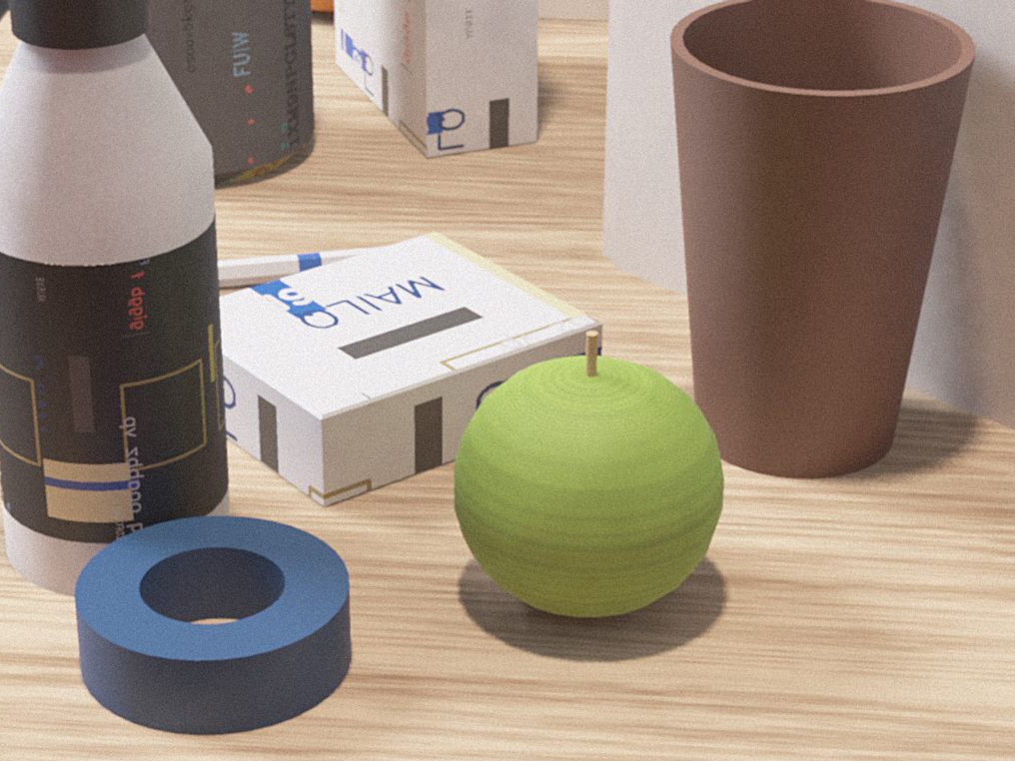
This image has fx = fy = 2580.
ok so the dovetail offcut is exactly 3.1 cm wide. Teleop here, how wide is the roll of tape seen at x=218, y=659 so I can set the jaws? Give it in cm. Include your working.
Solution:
Depth ≈ 55.6 cm
Endpoints: (77, 630), (350, 620)
Span in the image = √((350 - 77)² + (630 - 620)²) = 273 px
Physical span = depth × span in the image / focal length = 55.6 × 273 / 2580 = 5.9 cm
